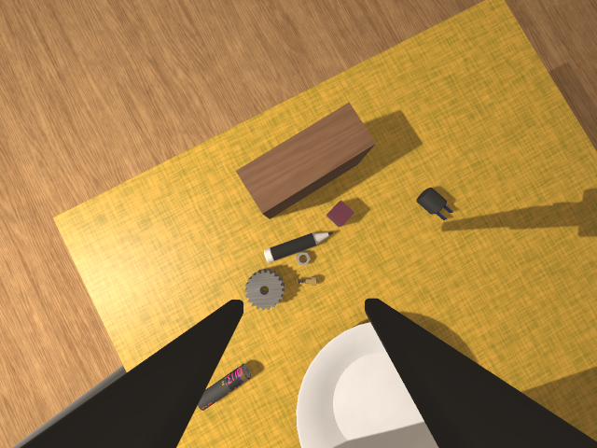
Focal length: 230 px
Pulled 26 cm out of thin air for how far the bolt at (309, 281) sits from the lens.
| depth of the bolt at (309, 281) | 28.7 cm |
